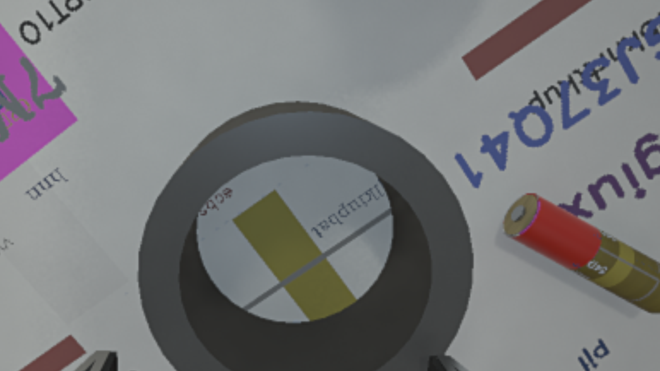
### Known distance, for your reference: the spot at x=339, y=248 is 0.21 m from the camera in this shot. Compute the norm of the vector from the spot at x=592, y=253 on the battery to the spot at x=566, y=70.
0.07 m

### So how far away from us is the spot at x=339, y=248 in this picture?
0.21 m

